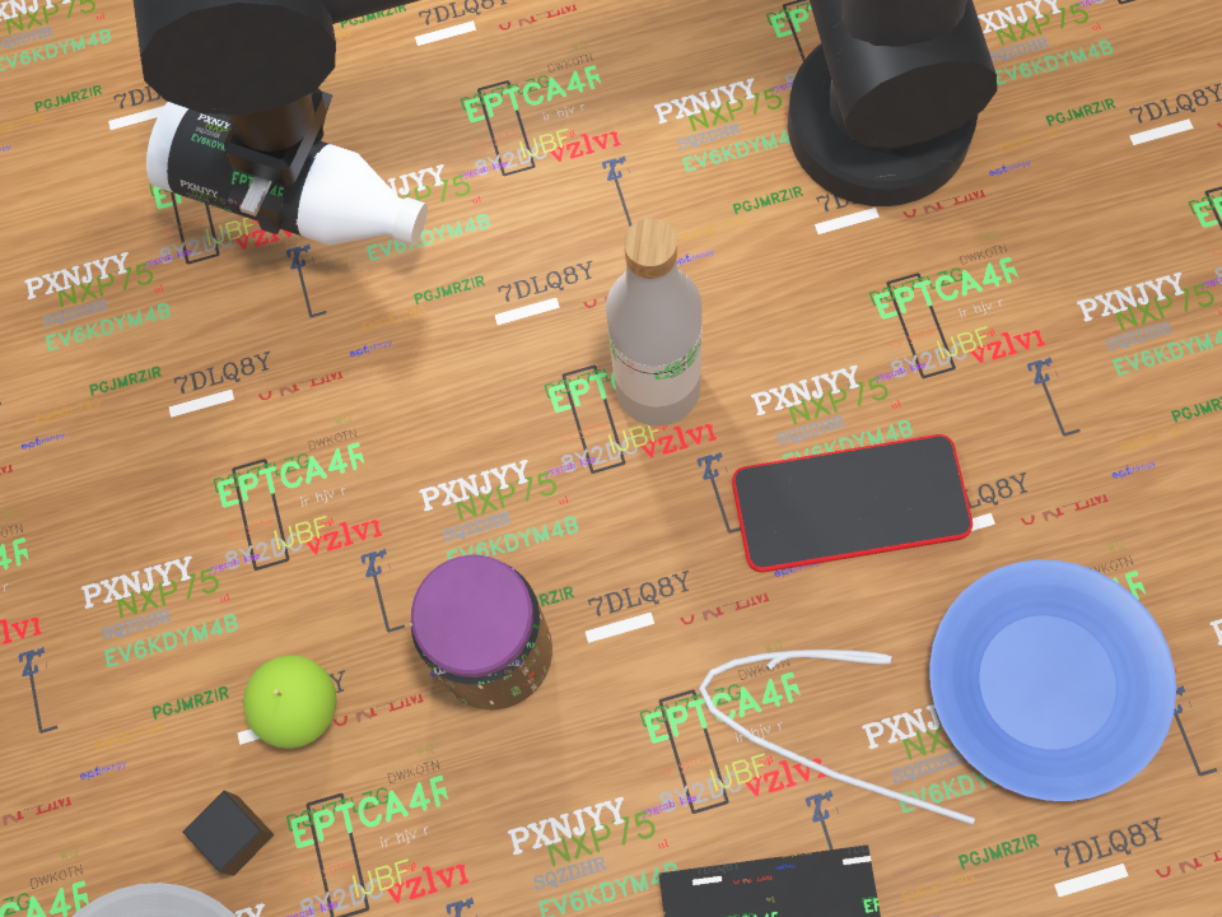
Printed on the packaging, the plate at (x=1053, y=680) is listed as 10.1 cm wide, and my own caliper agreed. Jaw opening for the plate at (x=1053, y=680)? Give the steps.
Actual size: about 10.1 cm, as given
Answer: 10.1 cm
